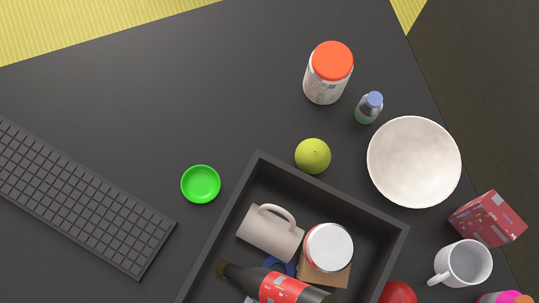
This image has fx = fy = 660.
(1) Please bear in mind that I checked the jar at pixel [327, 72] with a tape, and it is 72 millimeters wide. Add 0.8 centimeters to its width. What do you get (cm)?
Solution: 8 centimeters
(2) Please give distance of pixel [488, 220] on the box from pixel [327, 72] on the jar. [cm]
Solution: 35 centimeters
